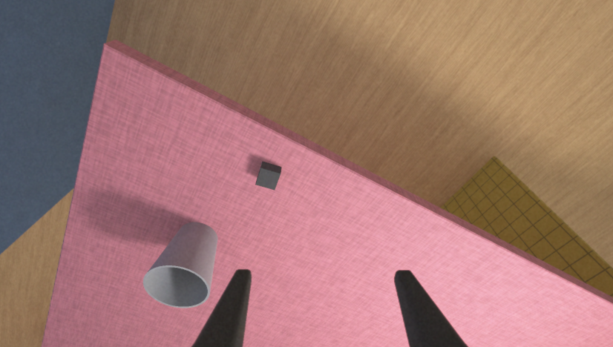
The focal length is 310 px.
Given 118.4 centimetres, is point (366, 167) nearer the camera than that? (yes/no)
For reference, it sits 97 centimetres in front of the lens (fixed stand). Yes.
